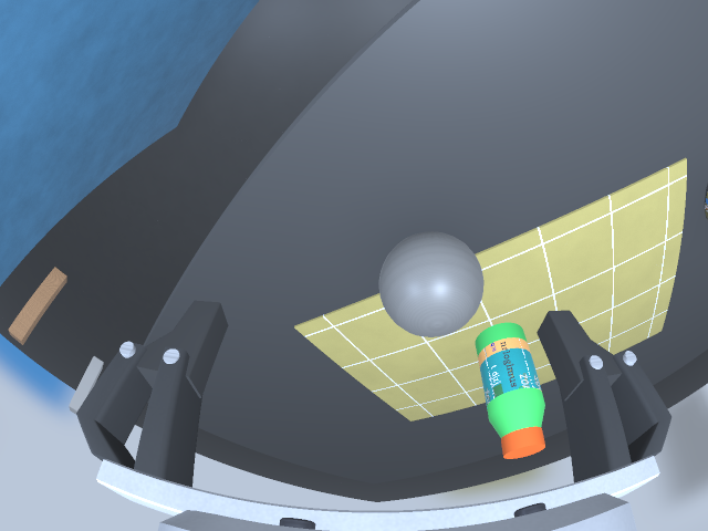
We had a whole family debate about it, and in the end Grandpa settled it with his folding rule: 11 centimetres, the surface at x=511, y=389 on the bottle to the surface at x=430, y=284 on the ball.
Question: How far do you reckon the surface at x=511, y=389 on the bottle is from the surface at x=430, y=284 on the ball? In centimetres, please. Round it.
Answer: That's given as 11 centimetres.

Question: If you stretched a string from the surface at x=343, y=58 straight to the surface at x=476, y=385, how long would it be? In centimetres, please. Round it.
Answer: 76 centimetres

